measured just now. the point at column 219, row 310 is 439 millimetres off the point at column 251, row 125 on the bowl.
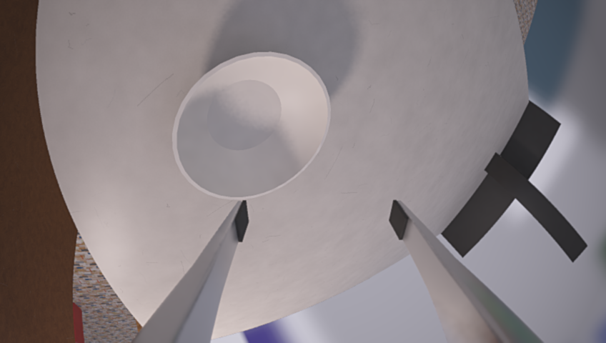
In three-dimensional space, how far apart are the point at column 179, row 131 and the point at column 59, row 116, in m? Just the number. 0.104
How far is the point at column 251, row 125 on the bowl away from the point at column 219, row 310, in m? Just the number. 0.439
